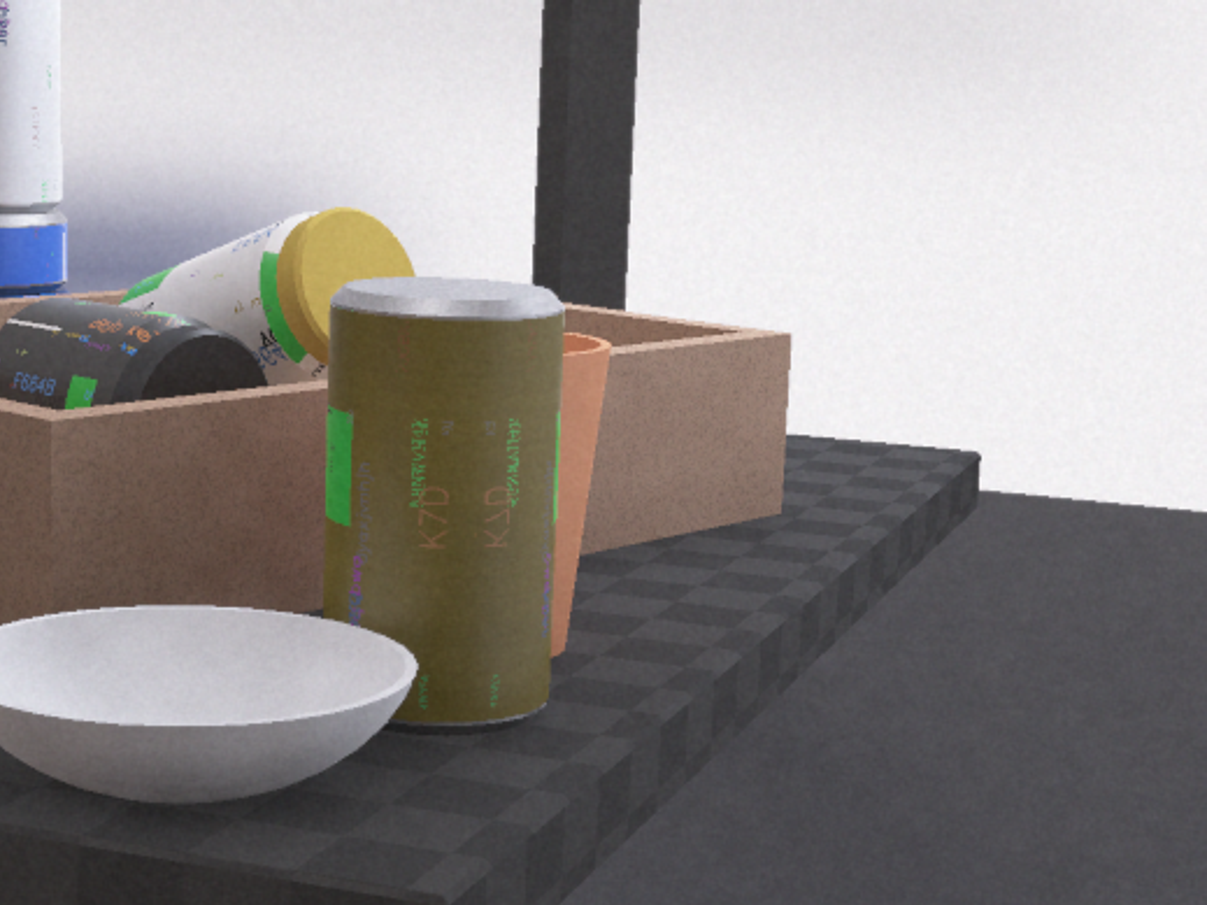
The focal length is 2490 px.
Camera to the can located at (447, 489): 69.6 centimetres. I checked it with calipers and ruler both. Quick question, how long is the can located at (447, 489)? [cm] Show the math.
Distance from the camera: about 69.6 cm (from the question)
Edges: (437, 734), (447, 278)
Size in pixels = sqrt((447 - 437)^2 + (734 - 278)^2) = 456 px
Actual size = distance from the camera * size in pixels / focal length = 69.6 * 456 / 2490 = 12.7 cm
